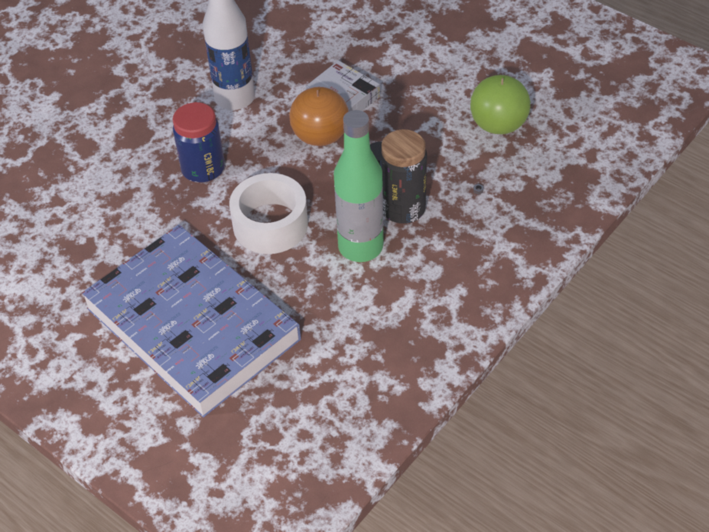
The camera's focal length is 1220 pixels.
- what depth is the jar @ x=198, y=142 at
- 162 cm
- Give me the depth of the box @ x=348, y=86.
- 177 cm
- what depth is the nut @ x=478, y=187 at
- 167 cm
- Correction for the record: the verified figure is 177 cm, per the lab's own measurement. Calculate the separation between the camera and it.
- 177 cm
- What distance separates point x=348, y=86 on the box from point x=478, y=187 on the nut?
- 27 cm
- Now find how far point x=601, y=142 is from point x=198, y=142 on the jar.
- 60 cm
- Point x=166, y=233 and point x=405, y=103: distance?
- 44 cm
